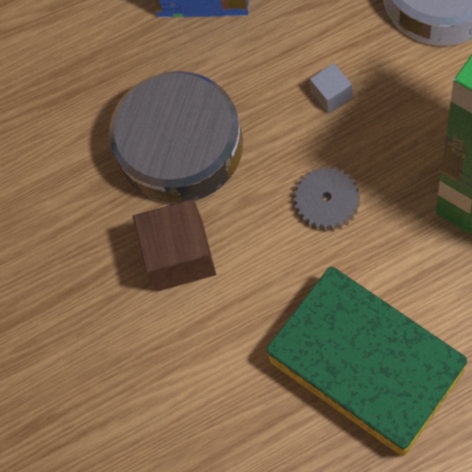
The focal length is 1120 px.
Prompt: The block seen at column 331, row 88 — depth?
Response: Measured from the camera, the block seen at column 331, row 88 is 29.9 inches away.

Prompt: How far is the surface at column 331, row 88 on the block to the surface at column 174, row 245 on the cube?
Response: From the surface at column 331, row 88 on the block to the surface at column 174, row 245 on the cube it is 6.1 inches.

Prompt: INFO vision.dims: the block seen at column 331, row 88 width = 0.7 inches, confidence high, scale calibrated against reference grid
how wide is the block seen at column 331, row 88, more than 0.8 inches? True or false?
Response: false

